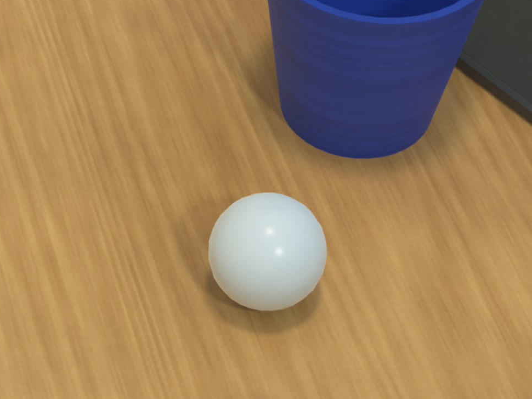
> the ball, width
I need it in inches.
1.5
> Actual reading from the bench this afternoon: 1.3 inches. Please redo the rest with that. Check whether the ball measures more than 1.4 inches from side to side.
No
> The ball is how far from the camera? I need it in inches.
19
